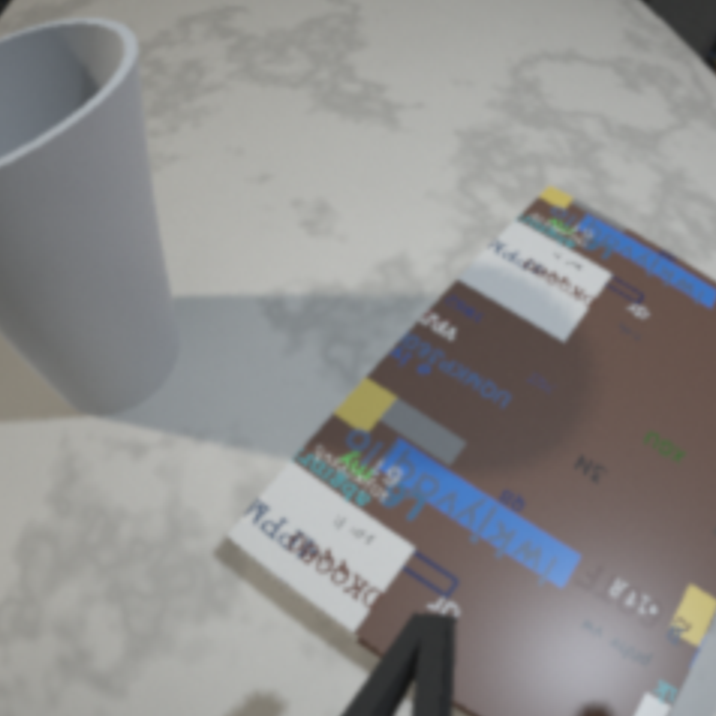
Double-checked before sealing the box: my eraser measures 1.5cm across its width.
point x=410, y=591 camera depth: 15cm.
